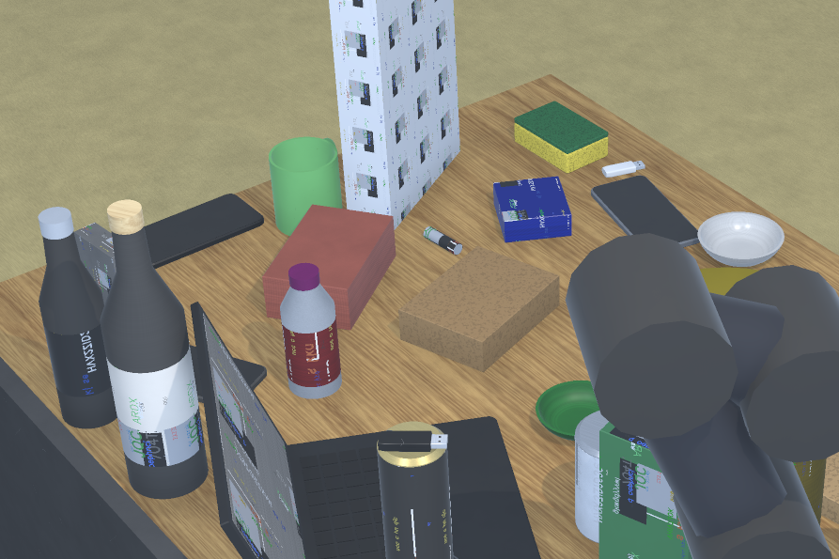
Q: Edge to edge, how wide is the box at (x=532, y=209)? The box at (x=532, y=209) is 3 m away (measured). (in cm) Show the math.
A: Distance ≈ 300.0 cm (as stated)
Endpoints: (496, 213), (567, 205)
Size in the image = √((567 - 496)² + (213 - 205)²) = 71 px
Focal length ≈ 2020 px
True size = distance · size in the image / focal length = 300.0 · 71 / 2020 = 10.5 cm
